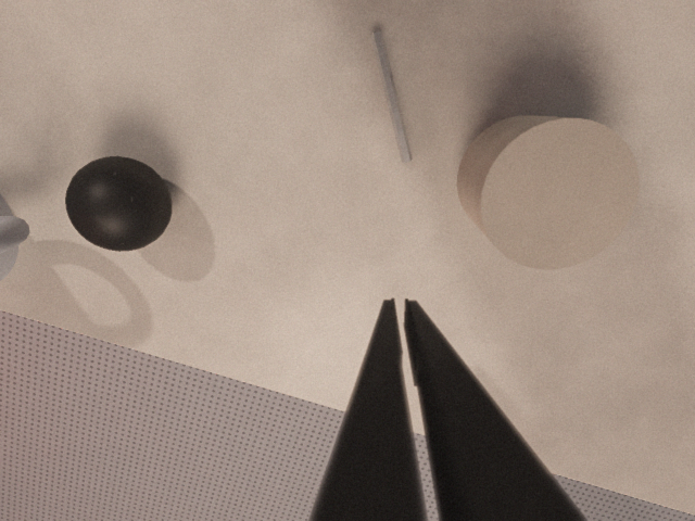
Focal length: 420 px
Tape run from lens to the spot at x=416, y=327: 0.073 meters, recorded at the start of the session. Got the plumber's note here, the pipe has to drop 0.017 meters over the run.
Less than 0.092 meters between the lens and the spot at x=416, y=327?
Yes.
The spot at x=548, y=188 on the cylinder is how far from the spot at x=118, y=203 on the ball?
0.116 meters.
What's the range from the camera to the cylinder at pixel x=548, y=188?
0.108 meters.
